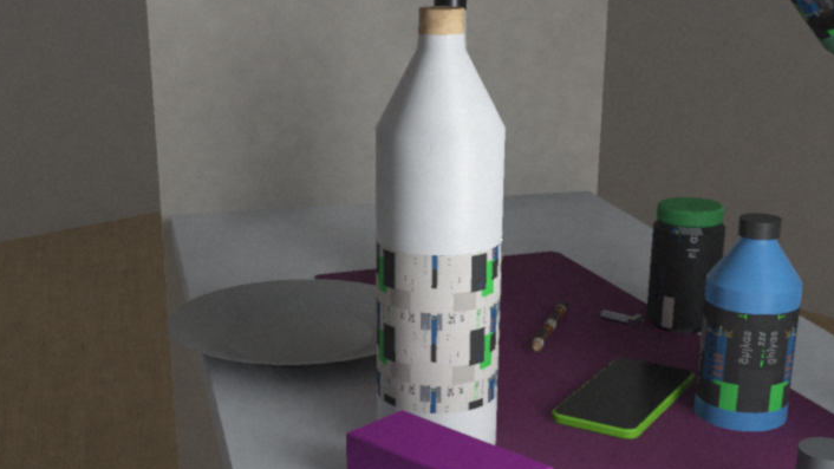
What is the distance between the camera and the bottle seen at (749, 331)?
884mm
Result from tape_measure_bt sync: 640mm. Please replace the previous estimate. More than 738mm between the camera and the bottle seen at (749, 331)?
Nope
